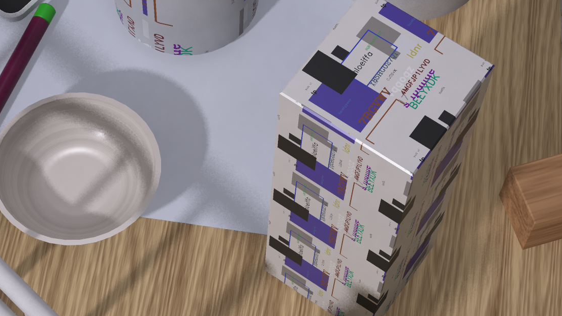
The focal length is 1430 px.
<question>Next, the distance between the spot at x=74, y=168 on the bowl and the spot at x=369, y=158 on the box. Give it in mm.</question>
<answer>245</answer>
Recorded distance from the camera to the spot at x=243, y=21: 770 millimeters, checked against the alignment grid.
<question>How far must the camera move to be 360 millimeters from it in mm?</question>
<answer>410</answer>
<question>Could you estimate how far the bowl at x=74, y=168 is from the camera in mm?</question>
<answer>739</answer>
